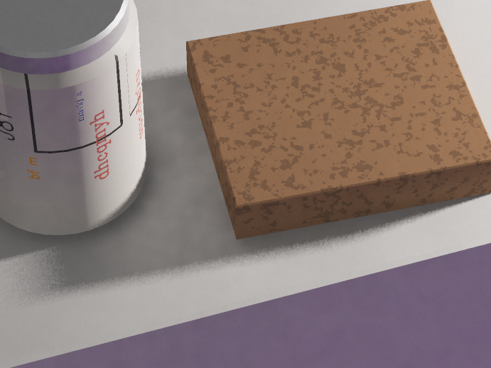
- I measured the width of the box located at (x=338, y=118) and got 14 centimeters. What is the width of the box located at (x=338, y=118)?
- 14 centimeters.
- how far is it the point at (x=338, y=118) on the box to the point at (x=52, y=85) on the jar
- 17.5 centimeters.
